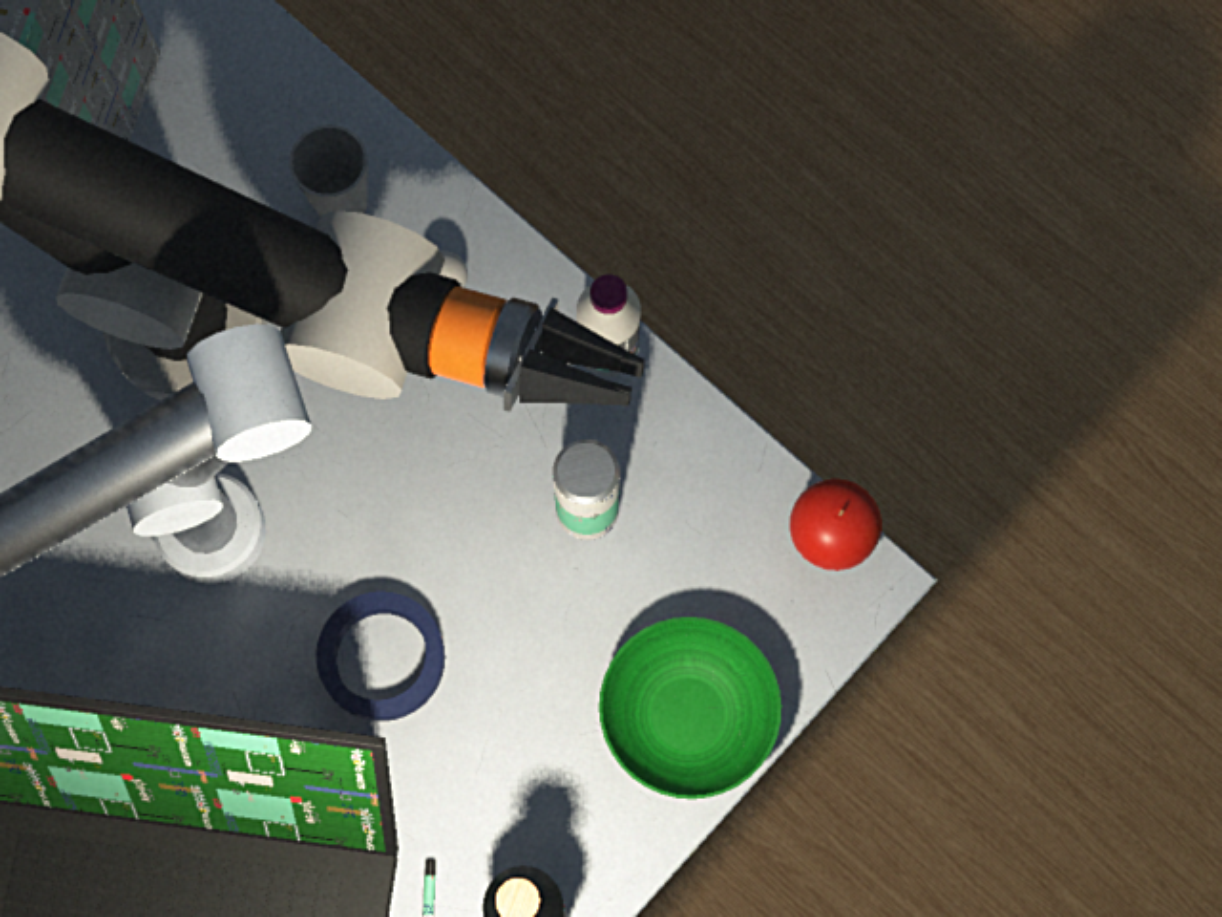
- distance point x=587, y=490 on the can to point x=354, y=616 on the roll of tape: 0.24 m
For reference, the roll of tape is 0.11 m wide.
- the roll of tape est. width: 0.11 m
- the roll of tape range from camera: 1.71 m
